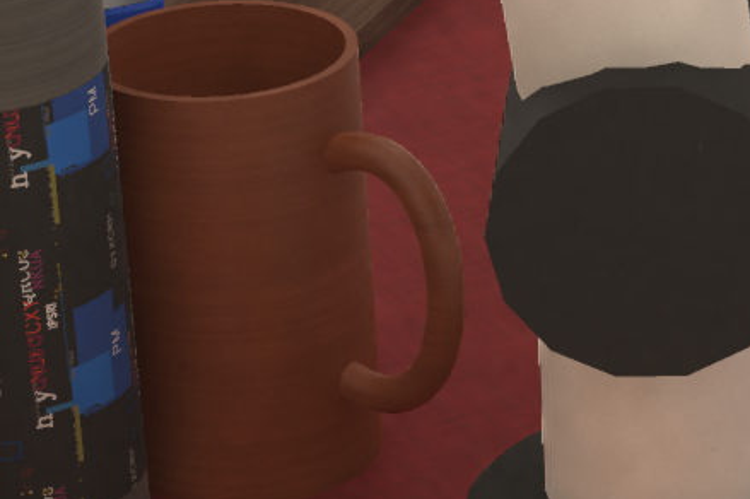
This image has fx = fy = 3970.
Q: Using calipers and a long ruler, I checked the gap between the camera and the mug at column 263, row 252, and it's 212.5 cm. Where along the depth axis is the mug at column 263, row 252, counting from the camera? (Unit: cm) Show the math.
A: Depth = 212.5 cm (from the question)
Answer: 212.5 cm
